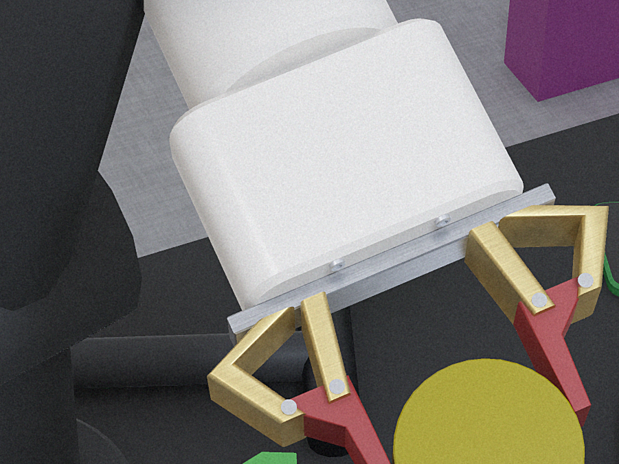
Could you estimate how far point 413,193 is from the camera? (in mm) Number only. 629
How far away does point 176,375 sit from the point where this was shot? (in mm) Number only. 1045
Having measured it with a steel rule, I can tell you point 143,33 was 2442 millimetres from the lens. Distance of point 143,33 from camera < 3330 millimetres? yep
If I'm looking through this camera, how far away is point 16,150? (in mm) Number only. 729
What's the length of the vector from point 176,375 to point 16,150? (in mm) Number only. 332
